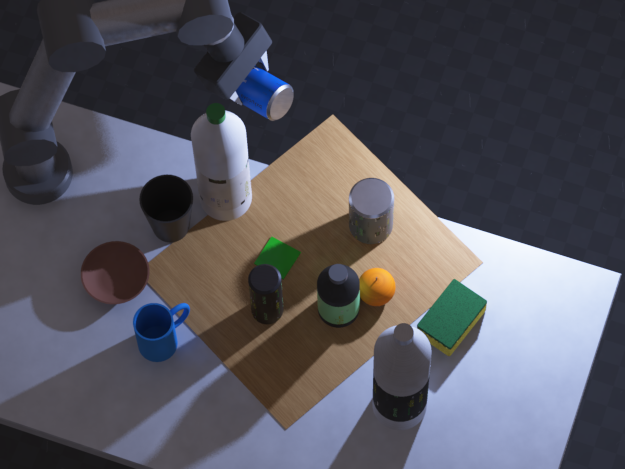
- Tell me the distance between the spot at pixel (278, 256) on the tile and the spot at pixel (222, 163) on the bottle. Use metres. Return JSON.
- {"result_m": 0.24}
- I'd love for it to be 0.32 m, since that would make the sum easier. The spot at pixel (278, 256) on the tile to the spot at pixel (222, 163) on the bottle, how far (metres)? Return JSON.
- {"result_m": 0.24}
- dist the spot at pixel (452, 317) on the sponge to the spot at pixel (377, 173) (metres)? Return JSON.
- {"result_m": 0.3}
